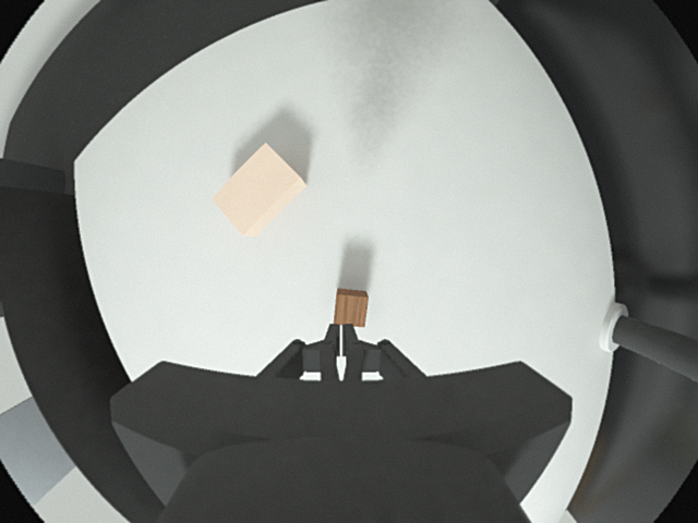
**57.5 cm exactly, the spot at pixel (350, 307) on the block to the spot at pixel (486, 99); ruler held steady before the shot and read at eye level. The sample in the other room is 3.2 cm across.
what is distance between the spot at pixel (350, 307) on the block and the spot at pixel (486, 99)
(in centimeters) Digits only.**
57.5

